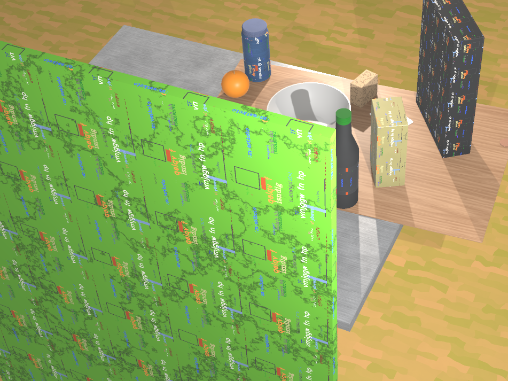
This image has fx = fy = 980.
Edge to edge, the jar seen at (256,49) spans 0.06 meters.
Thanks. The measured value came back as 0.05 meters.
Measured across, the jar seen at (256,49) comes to 0.05 meters.
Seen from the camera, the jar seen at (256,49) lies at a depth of 1.83 meters.
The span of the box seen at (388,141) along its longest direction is 0.15 meters.
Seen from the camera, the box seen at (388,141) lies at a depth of 1.6 meters.
